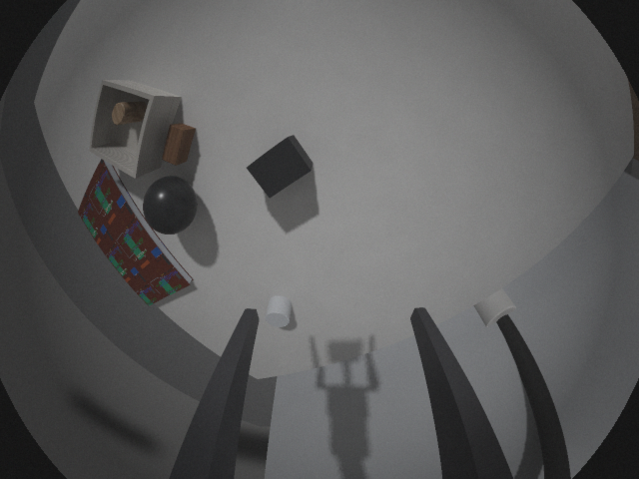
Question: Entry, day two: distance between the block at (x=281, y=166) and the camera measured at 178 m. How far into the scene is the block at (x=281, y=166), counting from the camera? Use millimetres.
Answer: I think there's been a mix-up: it looks like 178 mm, not 178 m.

